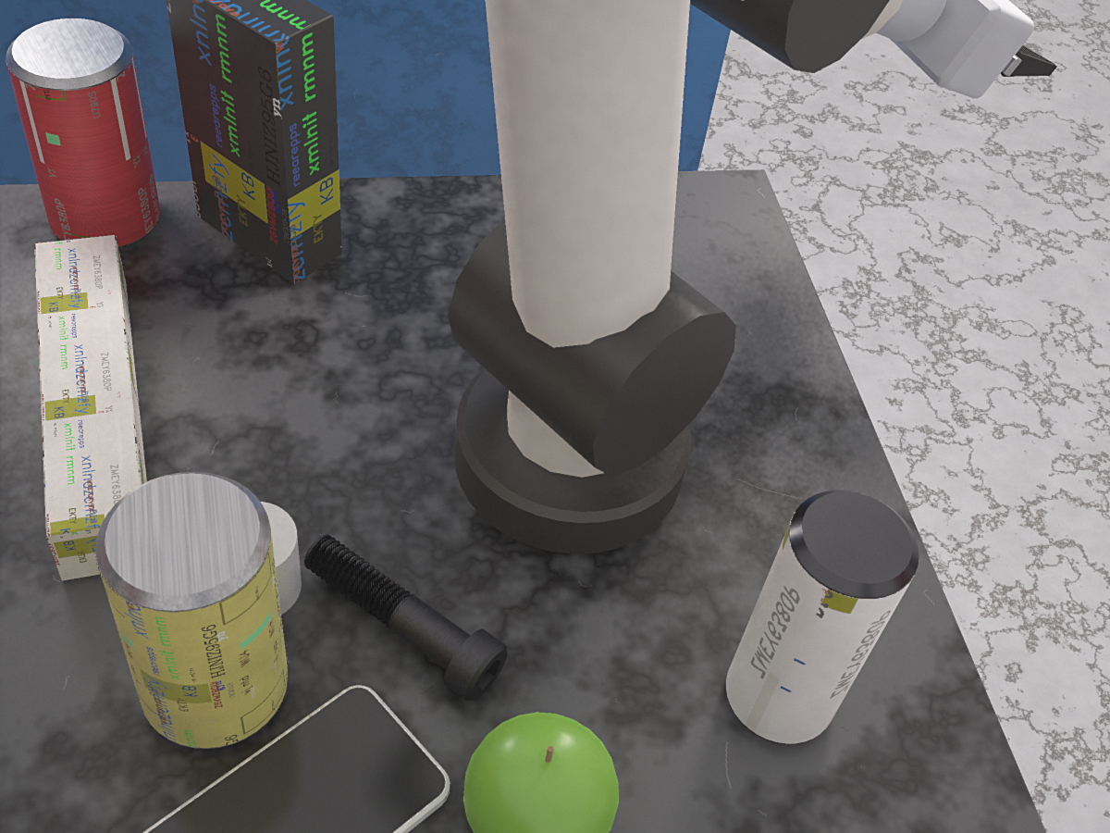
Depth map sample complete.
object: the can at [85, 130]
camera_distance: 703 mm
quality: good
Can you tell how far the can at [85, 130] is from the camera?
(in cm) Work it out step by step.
Depth ≈ 70.3 cm, as given
No estimate is needed, so the answer is 70.3 cm.
